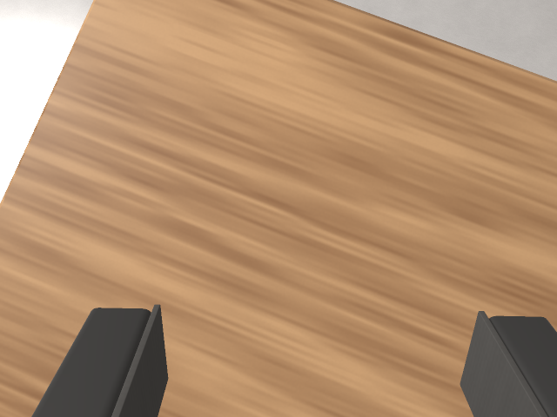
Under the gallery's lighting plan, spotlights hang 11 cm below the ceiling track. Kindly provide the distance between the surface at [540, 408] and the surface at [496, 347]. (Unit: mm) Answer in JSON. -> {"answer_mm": 16}
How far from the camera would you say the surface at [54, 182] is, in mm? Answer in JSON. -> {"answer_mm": 165}
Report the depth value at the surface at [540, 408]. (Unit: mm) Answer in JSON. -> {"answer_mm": 81}
